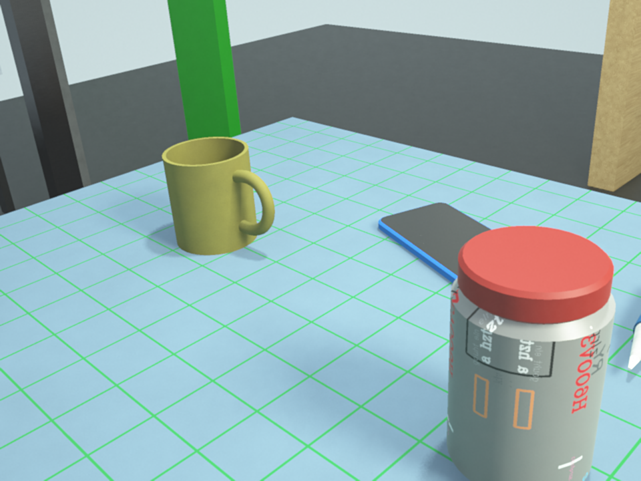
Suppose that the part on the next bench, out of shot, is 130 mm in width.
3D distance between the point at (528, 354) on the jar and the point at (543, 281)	30 mm.
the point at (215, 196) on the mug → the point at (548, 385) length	326 mm.
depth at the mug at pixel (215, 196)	545 mm.
